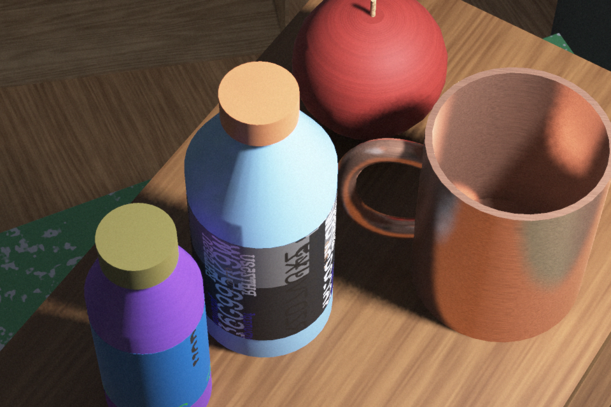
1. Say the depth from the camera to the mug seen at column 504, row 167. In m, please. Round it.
The camera depth at the mug seen at column 504, row 167 is 0.7 m.
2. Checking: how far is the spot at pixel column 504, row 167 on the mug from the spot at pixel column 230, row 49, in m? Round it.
The segment joining the spot at pixel column 504, row 167 on the mug and the spot at pixel column 230, row 49 has a length of 1.86 m.
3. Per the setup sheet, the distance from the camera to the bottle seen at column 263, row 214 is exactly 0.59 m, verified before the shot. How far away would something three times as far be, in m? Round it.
That would be 1.77 m.
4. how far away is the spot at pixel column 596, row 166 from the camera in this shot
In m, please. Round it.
The range from the camera to the spot at pixel column 596, row 166 is 0.65 m.
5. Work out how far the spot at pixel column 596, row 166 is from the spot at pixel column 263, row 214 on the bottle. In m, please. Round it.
Between the spot at pixel column 263, row 214 on the bottle and the spot at pixel column 596, row 166, the distance is 0.15 m.
